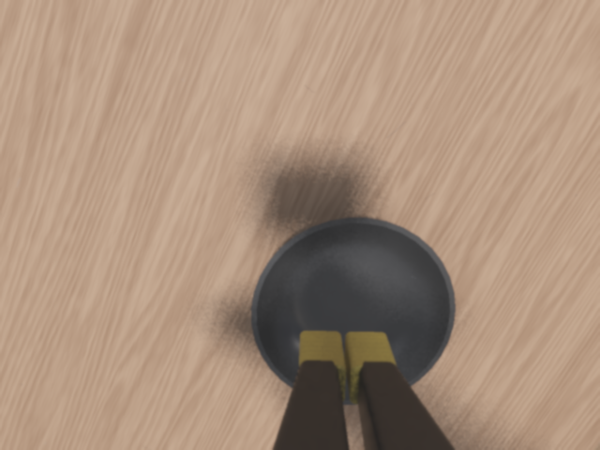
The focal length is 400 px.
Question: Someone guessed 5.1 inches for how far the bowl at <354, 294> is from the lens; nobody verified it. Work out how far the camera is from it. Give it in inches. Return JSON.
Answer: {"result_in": 9.3}

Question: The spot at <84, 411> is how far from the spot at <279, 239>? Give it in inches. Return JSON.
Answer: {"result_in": 6.7}

